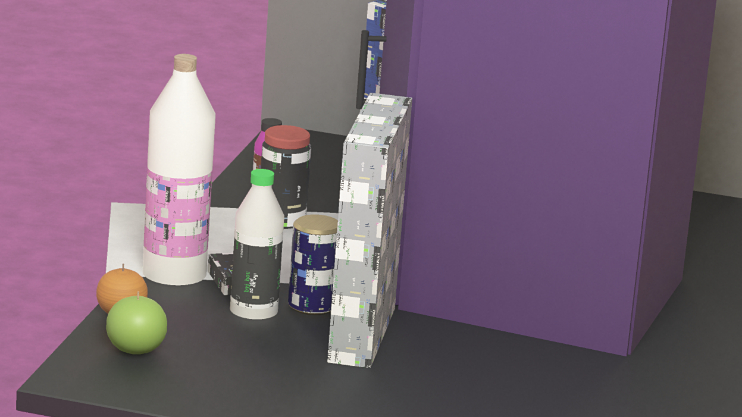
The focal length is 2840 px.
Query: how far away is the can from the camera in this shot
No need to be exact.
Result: 3.8 metres
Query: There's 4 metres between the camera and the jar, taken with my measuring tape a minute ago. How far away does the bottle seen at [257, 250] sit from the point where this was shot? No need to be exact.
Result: 3.7 metres
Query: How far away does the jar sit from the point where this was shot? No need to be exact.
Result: 4 metres
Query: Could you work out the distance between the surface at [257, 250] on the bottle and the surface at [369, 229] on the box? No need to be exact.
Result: 0.2 metres
